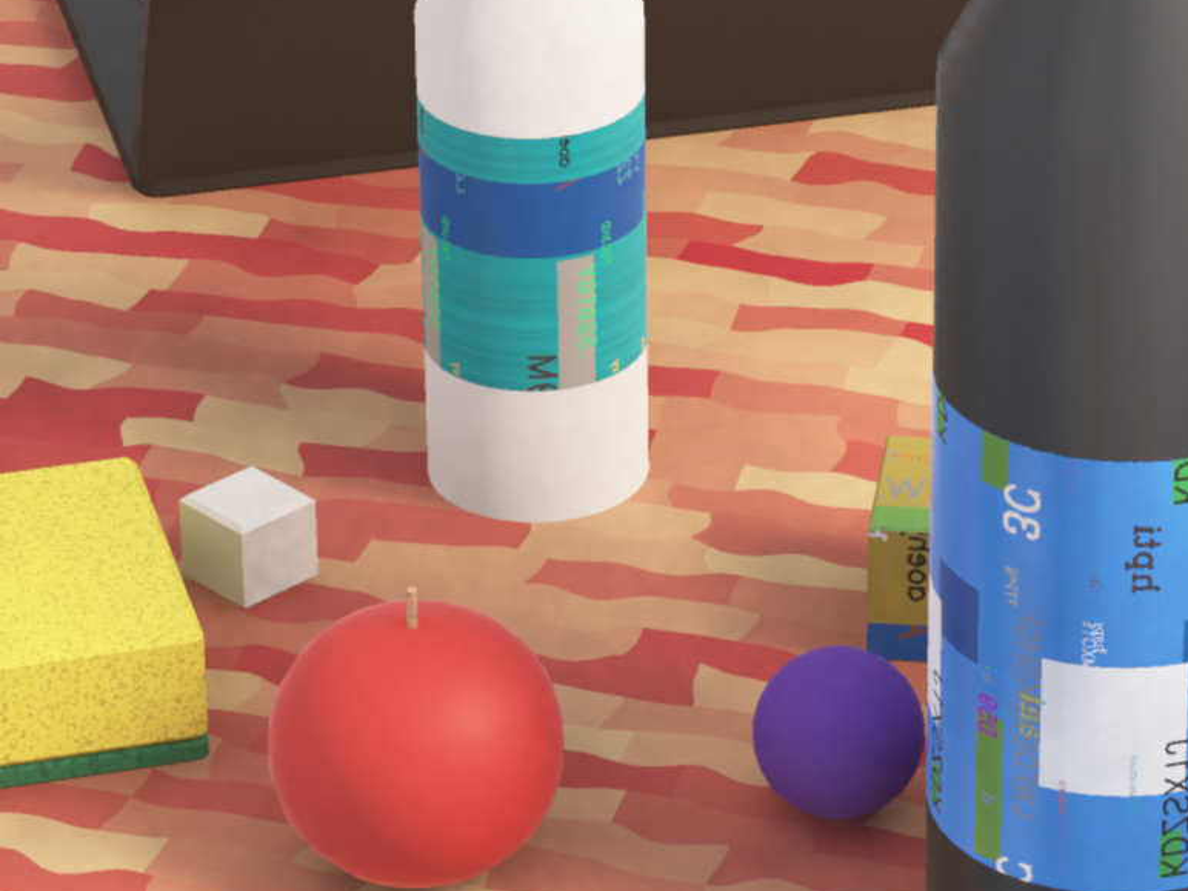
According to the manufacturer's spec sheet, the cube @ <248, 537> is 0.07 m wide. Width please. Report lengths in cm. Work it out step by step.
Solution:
Physical span ~ 7.0 cm (as stated)
So the width is 7.0 cm.
